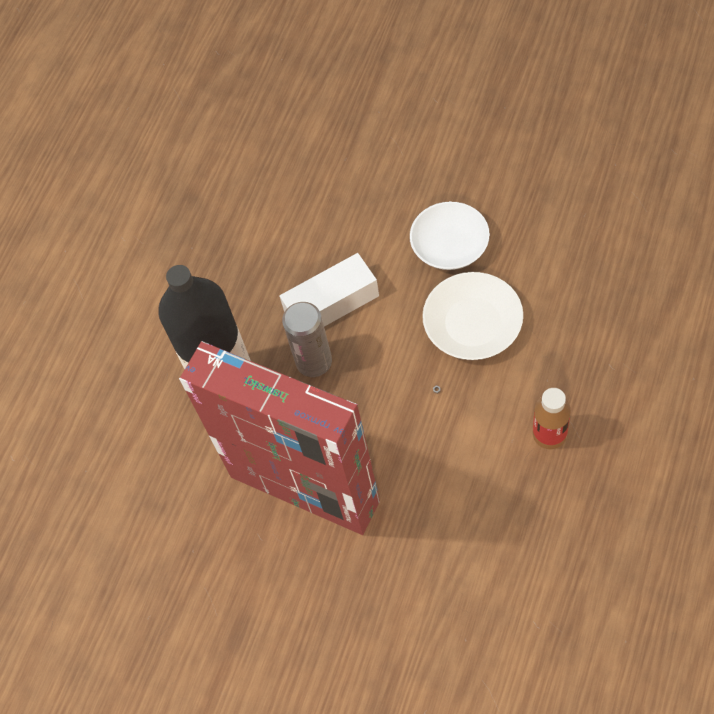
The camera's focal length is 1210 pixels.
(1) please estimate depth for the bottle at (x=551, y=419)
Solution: Approx. 5.1 feet.
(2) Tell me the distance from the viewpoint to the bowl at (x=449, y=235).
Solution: Approx. 5.9 feet.
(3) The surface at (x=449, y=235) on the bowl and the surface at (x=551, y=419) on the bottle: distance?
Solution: Approx. 1.2 feet.
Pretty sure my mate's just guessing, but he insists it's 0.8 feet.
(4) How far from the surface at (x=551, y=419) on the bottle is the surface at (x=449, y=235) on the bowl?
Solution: Approx. 1.2 feet.
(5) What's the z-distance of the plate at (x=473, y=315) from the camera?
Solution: Approx. 5.7 feet.
